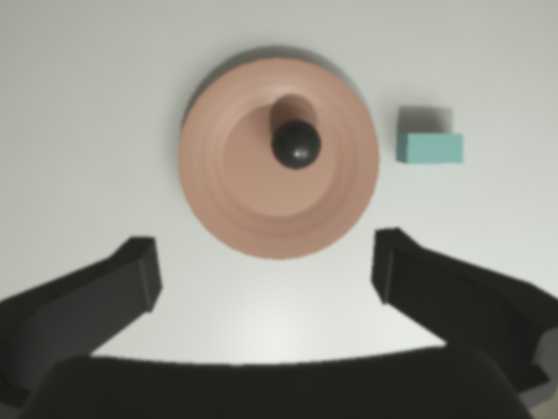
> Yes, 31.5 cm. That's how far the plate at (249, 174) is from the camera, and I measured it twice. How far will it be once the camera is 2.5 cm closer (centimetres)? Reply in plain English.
Going by the figure you gave, it's 29 cm.
